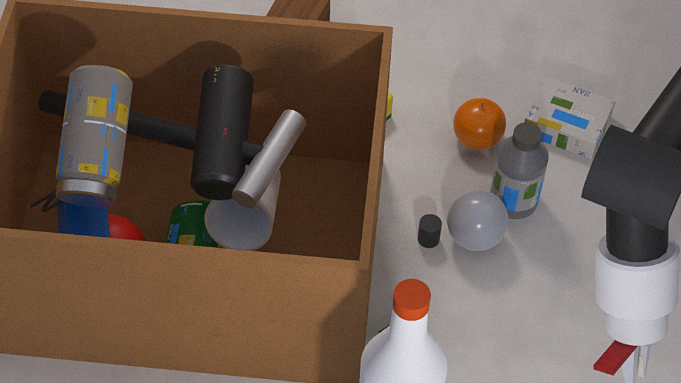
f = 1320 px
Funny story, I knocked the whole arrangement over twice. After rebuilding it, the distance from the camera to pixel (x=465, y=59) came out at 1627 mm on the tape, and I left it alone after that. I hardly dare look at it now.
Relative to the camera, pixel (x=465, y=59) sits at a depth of 1627 mm.
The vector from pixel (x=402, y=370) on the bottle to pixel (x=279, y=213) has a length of 401 mm.
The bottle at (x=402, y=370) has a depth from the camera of 1116 mm.
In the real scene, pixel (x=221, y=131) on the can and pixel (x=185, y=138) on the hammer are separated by 52 mm, point to point.
